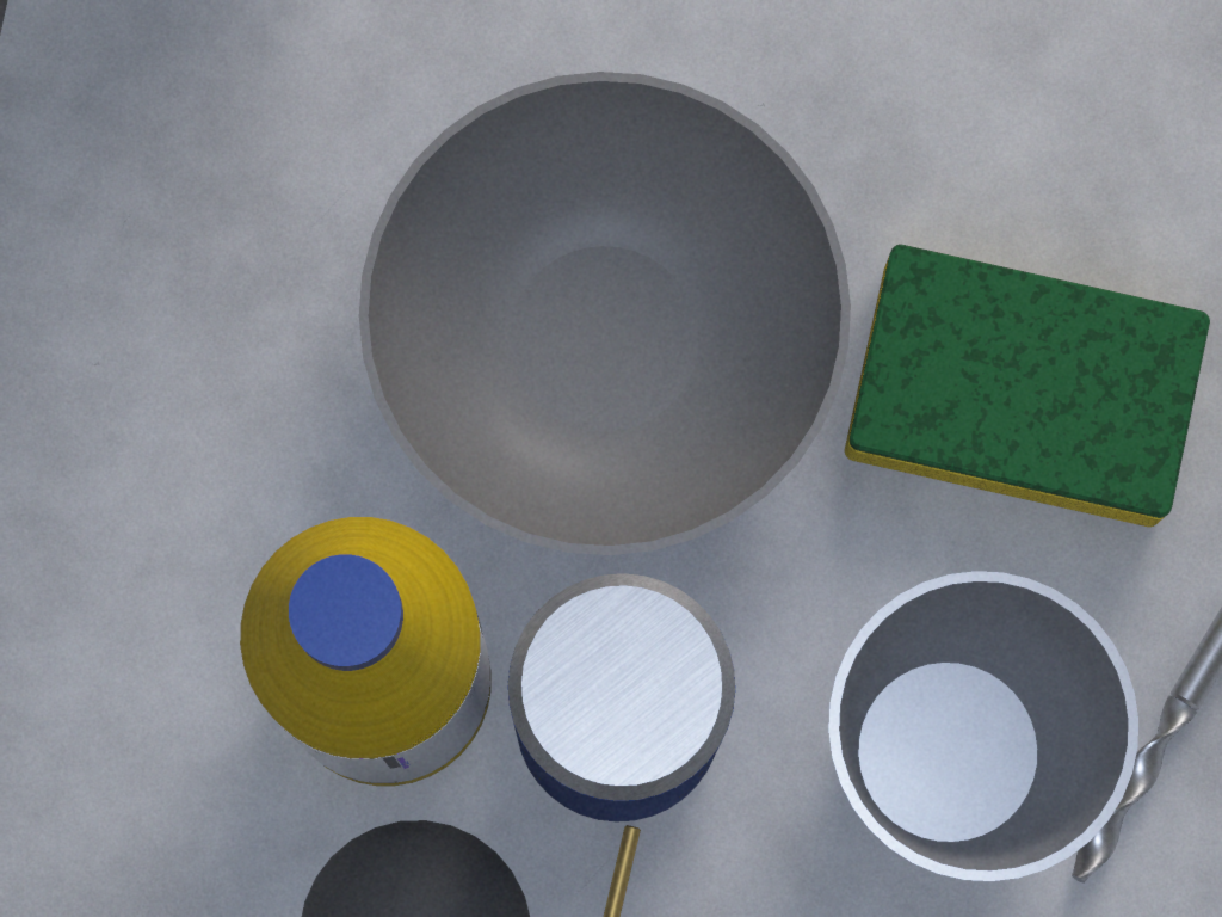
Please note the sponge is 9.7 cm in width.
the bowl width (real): 21.1 cm
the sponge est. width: 9.7 cm
